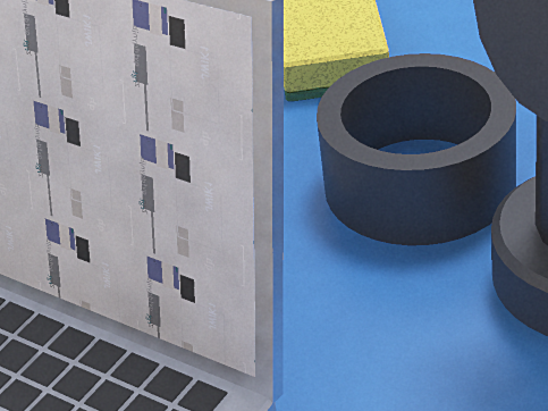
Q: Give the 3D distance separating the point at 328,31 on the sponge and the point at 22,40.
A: roughly 25.3 centimeters
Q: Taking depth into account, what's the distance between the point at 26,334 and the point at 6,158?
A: roughly 8.4 centimeters
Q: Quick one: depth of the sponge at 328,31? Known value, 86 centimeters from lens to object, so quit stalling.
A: 86 centimeters
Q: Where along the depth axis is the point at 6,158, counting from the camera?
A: roughly 67.7 centimeters
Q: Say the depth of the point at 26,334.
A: roughly 69.3 centimeters
